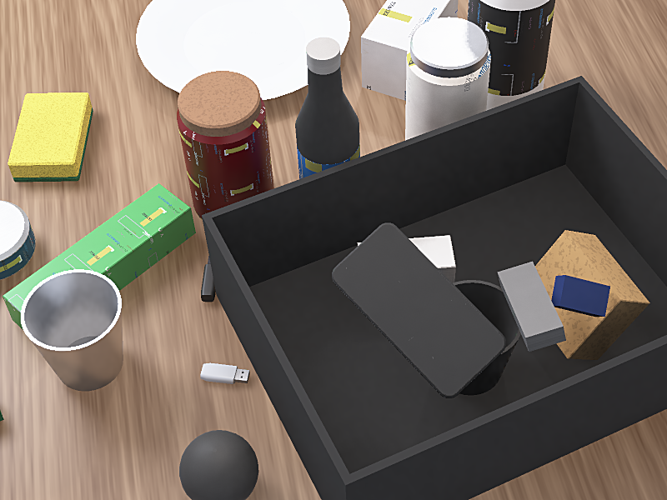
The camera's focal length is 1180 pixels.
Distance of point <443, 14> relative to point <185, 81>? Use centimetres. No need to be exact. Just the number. 30
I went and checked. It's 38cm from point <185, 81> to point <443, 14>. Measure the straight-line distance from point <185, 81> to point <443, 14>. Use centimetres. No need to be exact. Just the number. 38
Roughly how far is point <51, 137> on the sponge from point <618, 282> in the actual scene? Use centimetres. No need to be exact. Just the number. 78
